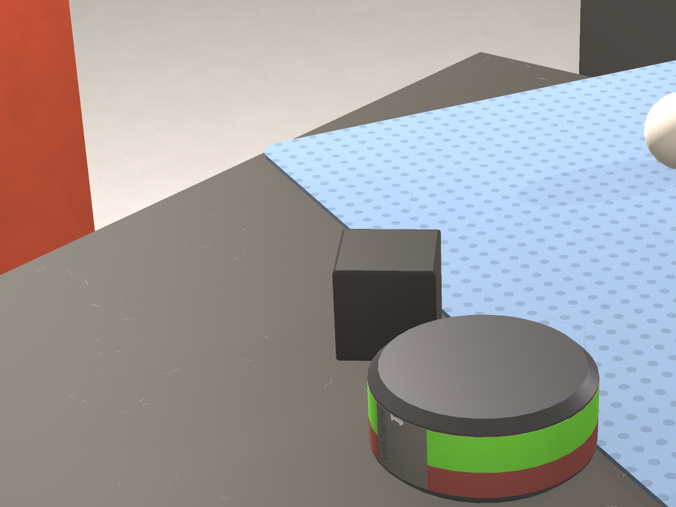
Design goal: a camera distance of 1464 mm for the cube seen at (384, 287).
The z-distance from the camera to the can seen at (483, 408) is 590 mm.
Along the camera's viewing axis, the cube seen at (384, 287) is 682 mm out.
